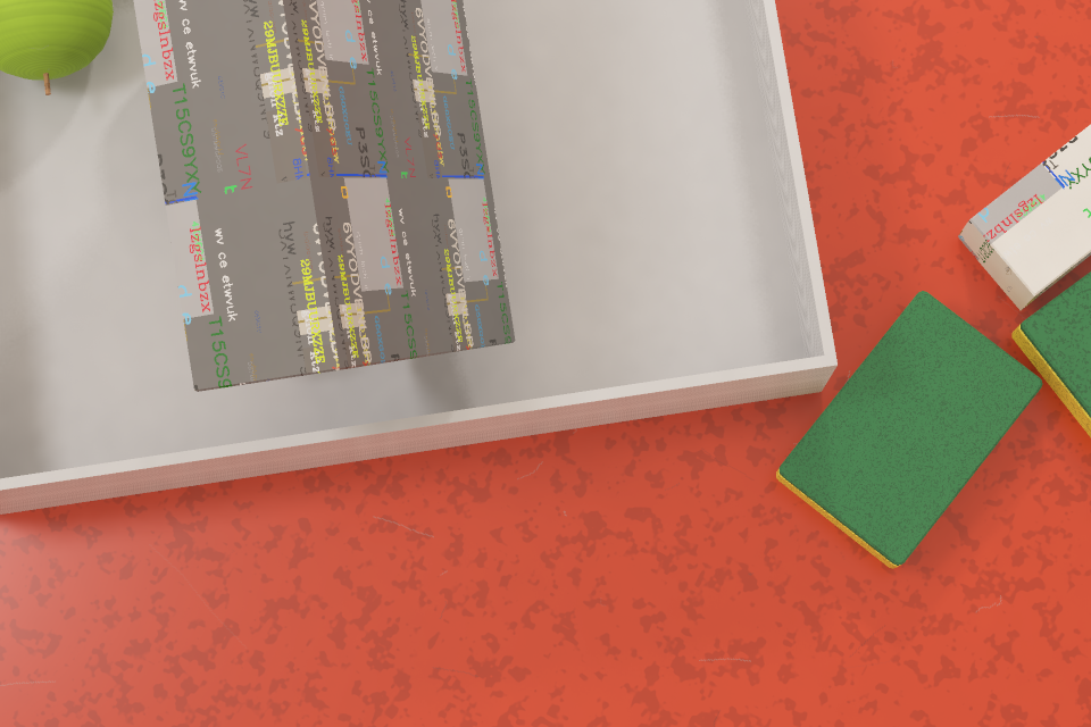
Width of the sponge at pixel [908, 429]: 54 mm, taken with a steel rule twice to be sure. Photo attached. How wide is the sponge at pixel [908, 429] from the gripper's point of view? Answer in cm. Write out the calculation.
True span = 5.4 cm (given)
Answer: 5.4 cm
